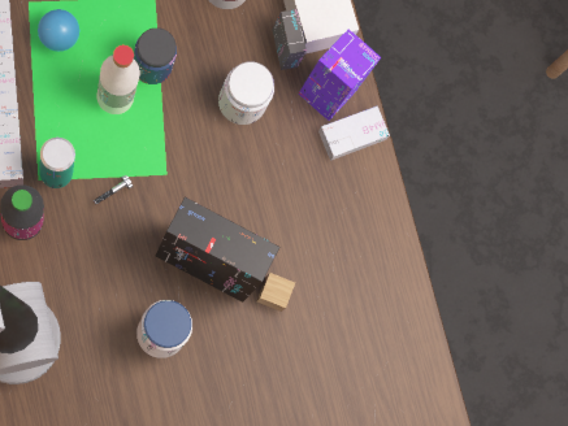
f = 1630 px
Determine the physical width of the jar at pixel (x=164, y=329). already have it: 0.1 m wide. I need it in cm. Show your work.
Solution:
True span ≈ 10.0 cm, as given
No estimate is needed, so the answer is 10.0 cm.
